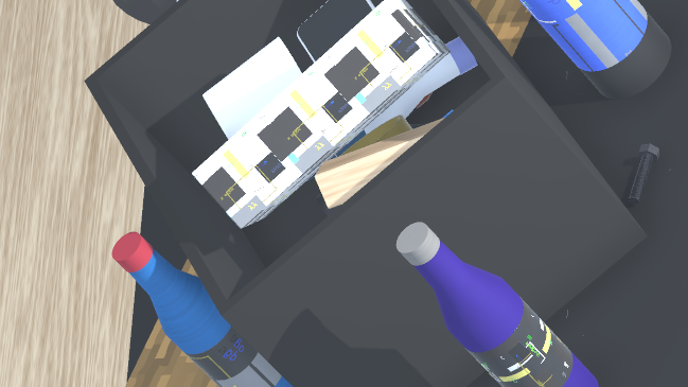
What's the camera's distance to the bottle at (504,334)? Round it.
roughly 3.4 m

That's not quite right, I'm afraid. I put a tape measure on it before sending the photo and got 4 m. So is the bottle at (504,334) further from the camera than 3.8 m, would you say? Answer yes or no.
yes

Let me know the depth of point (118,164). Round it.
roughly 6.7 m

